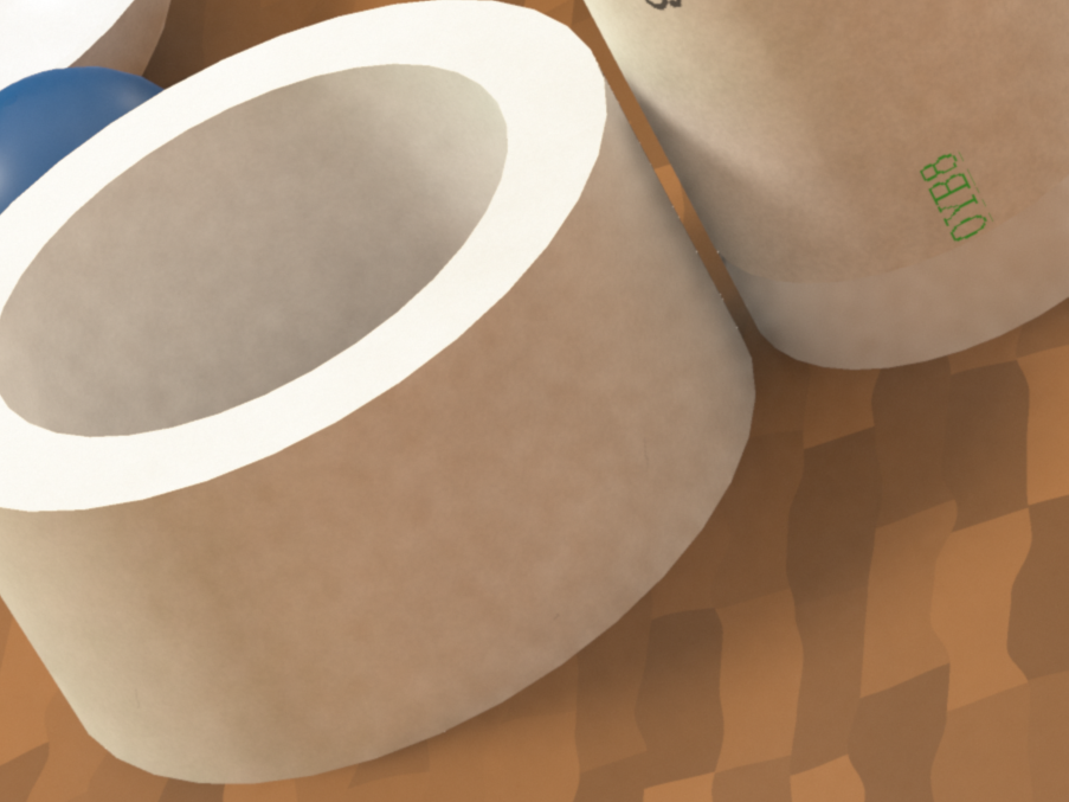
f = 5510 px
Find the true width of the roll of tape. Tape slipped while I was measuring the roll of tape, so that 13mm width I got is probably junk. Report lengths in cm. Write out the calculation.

Depth ≈ 71.9 cm
Endpoints: (5, 600), (664, 190)
Size in the image = √((664 - 5)² + (600 - 190)²) = 776 px
Real size = depth · size in the image / focal length = 71.9 · 776 / 5510 = 10.1 cm
